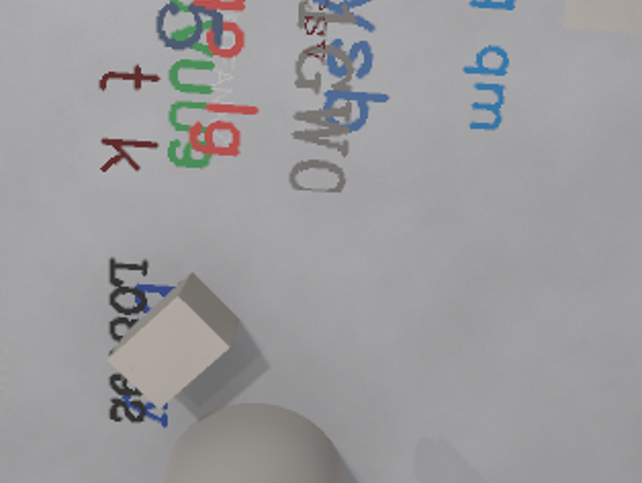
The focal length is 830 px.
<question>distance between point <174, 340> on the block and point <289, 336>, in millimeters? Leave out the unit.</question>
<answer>49</answer>
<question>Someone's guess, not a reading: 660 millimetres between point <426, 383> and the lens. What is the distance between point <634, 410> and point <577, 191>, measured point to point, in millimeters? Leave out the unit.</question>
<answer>93</answer>
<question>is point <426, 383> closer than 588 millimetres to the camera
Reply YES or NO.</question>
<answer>YES</answer>
